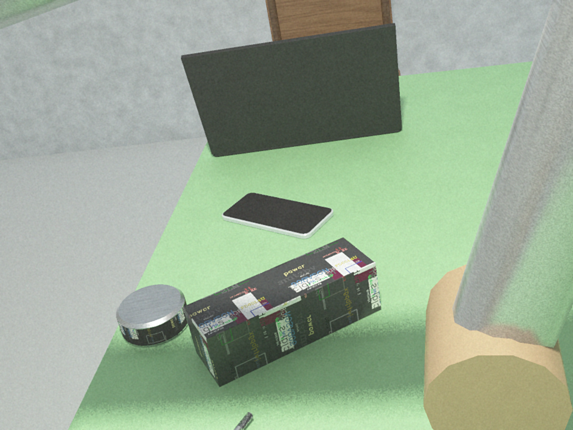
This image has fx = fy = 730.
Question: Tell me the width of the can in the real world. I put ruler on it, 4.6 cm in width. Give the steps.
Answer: Real span = 4.6 cm (from the question)
So the width is 4.6 cm.
